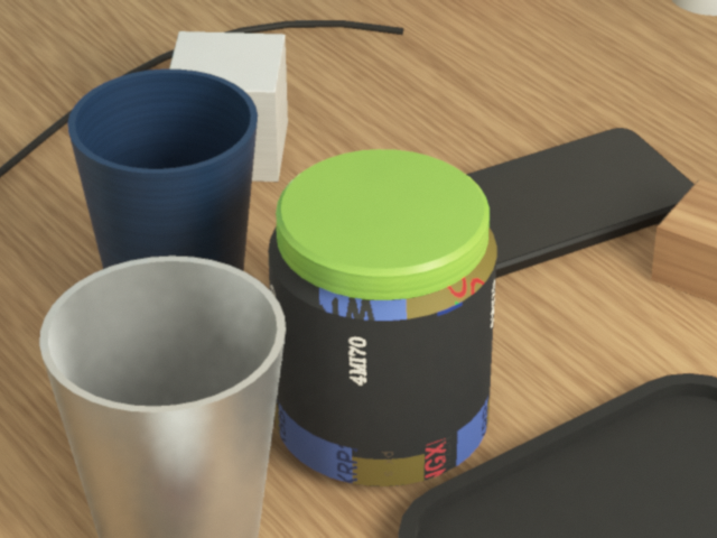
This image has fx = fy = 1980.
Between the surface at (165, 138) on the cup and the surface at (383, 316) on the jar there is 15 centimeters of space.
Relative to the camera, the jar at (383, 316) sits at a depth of 62.8 centimeters.
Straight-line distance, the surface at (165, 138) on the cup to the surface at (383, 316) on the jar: 15 centimeters.
